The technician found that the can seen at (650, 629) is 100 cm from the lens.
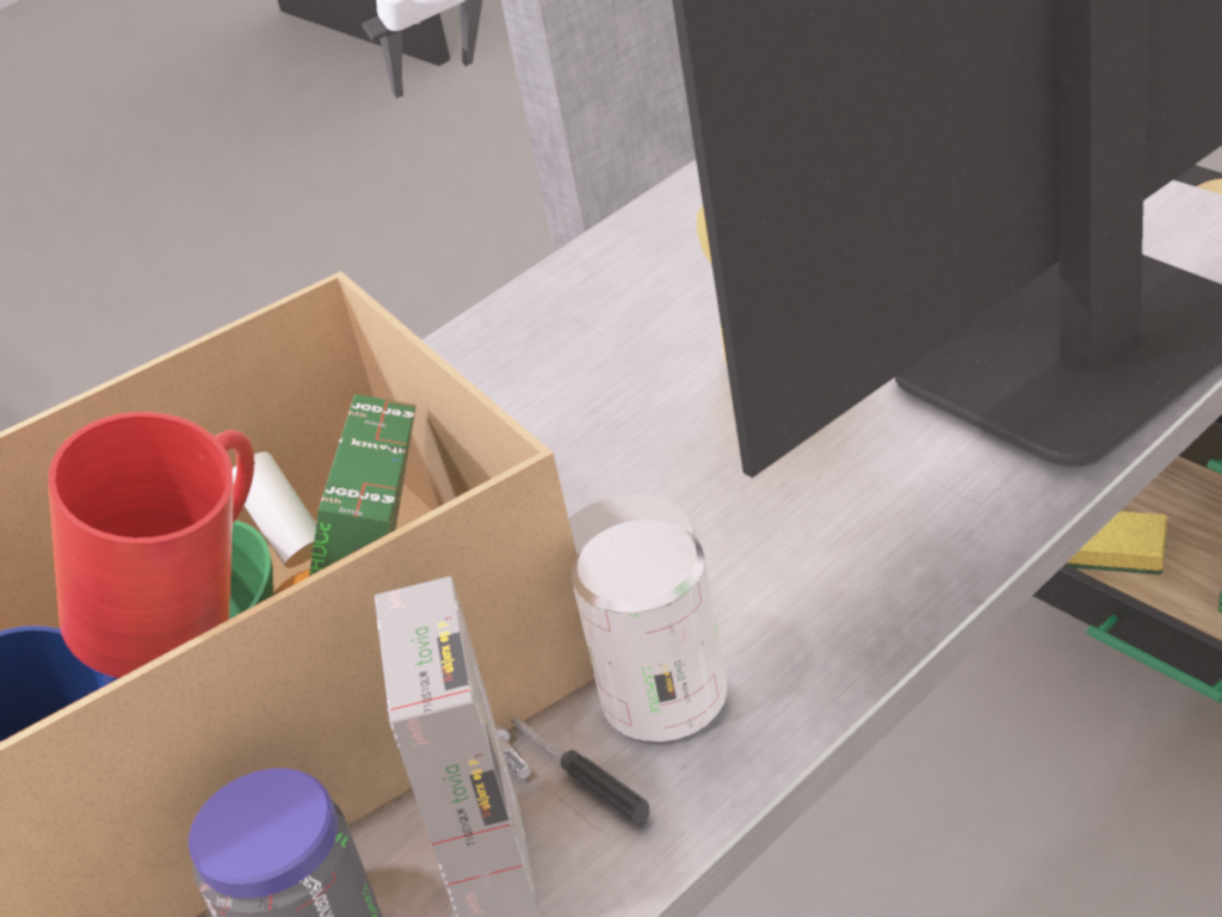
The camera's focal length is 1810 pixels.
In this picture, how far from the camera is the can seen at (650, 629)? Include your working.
Depth = 100.0 cm (given)
Answer: 100.0 cm
